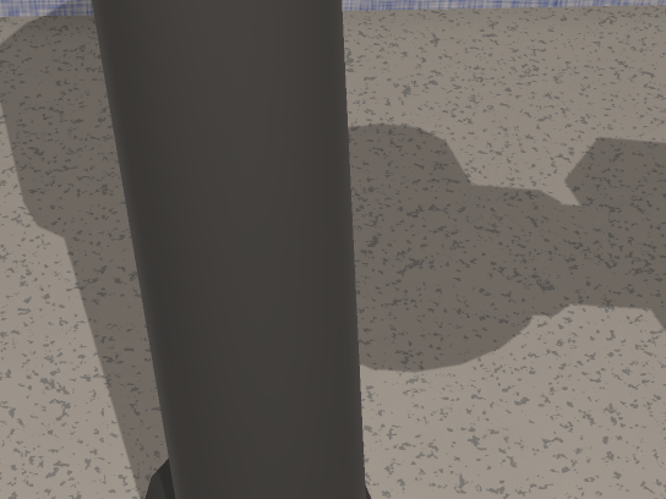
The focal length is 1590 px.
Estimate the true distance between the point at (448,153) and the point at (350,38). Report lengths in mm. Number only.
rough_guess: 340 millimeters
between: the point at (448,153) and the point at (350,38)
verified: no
147
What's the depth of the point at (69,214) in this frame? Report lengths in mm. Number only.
966
